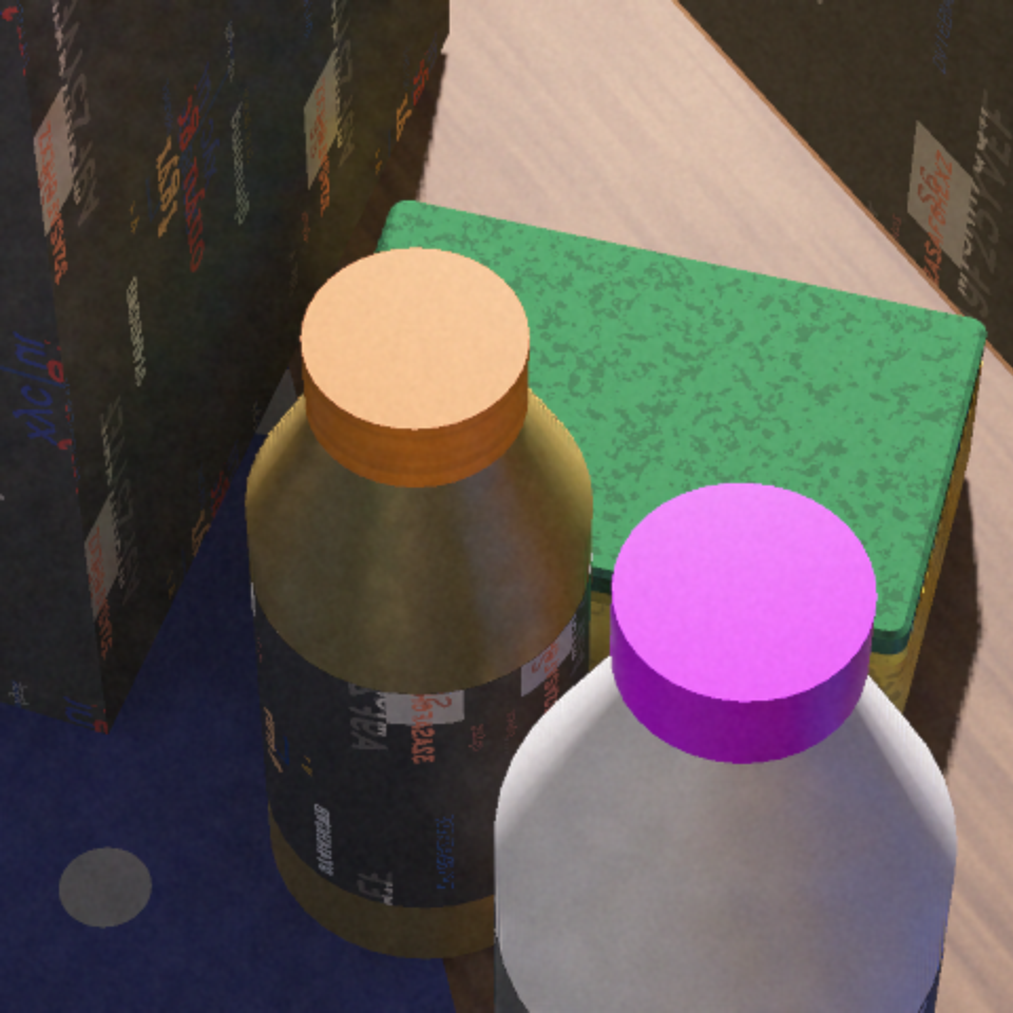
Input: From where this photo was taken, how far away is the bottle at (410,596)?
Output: 63.2cm
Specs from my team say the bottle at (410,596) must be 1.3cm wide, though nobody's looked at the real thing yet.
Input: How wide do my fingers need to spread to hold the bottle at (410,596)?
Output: 4.7cm
